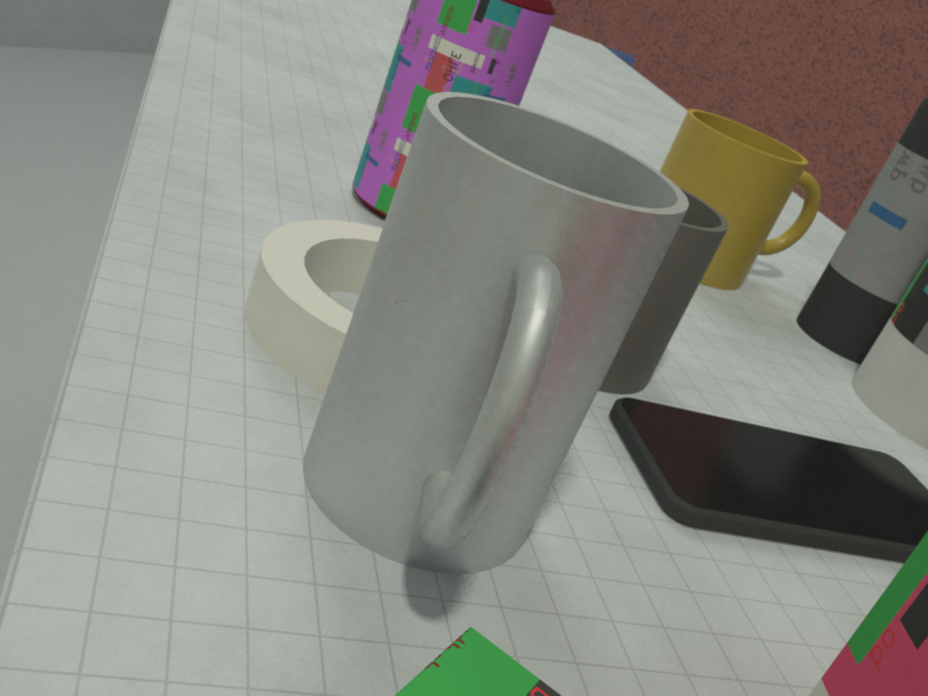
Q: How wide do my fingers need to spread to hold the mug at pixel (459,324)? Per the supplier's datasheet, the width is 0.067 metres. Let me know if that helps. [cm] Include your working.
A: True size = 6.7 cm (as stated)
Answer: 6.7 cm
